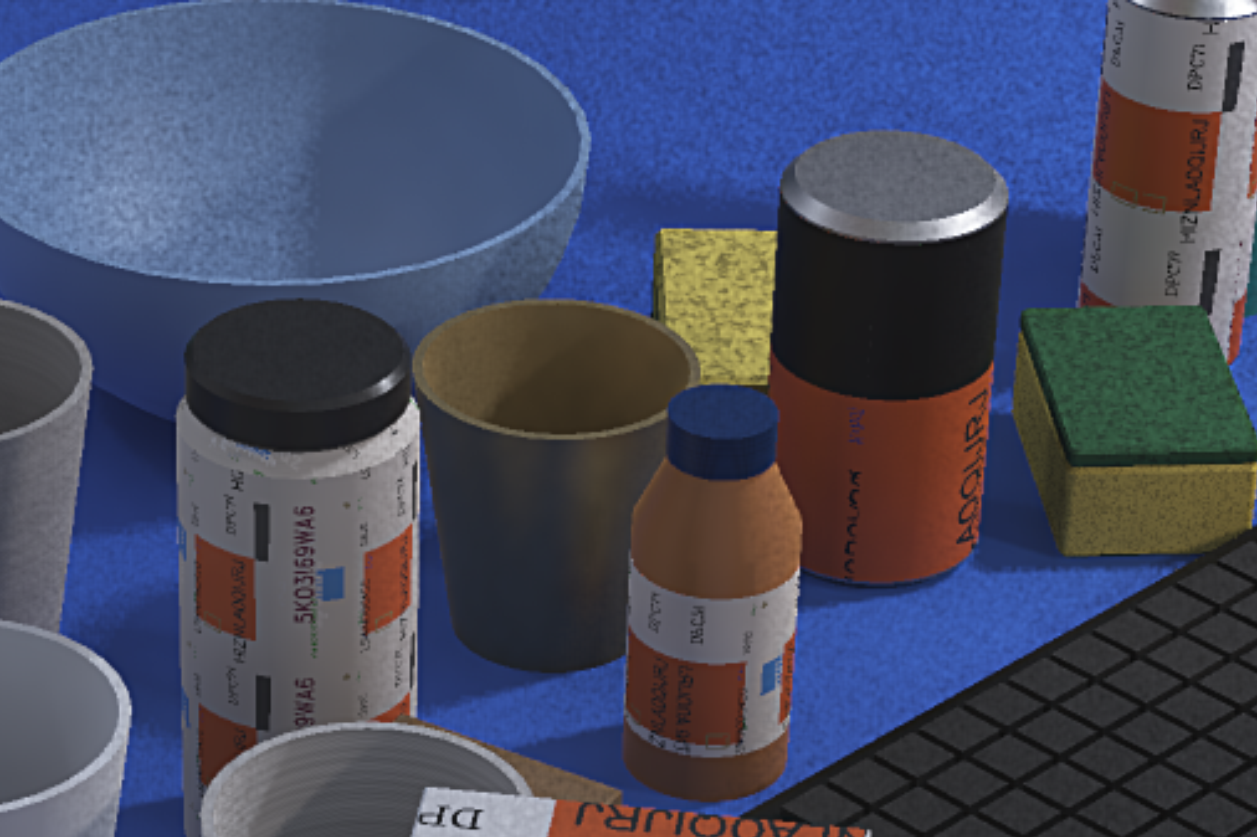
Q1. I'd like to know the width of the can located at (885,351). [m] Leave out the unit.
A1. 0.06

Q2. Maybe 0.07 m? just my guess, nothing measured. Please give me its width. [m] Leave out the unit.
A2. 0.06

